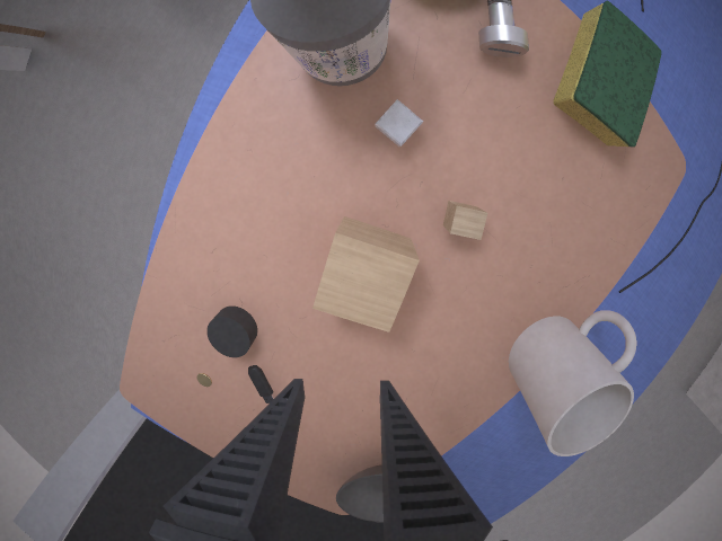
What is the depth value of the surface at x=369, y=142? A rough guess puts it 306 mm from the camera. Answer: About 234 mm
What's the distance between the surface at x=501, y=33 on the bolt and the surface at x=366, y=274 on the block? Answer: About 196 mm
